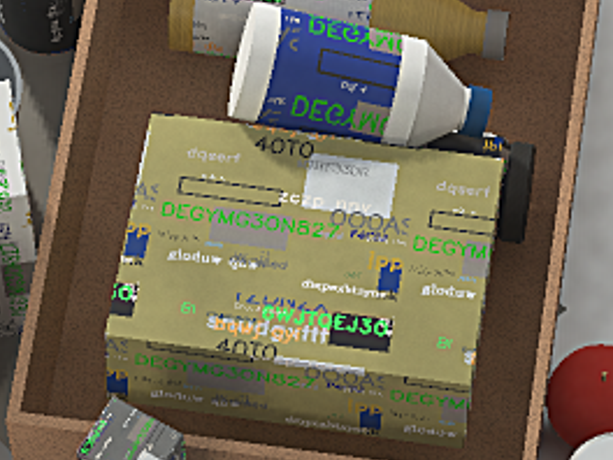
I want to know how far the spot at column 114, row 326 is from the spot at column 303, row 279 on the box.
Around 0.1 m.

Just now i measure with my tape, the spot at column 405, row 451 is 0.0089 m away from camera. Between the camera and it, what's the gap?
I think there's been a mix-up: it looks like 2.6 m, not 0.0089 m.

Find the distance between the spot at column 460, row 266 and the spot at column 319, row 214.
Around 0.1 m.

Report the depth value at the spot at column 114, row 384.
Around 2.5 m.

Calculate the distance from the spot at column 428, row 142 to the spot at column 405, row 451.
Around 0.2 m.

